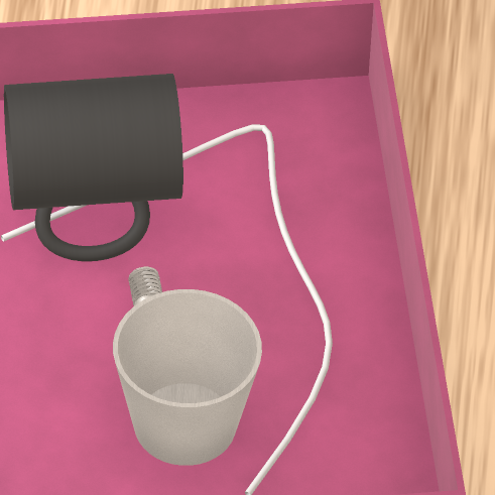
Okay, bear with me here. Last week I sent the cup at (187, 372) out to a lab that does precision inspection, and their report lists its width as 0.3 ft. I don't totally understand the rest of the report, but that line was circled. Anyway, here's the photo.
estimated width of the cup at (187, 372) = 0.3 ft
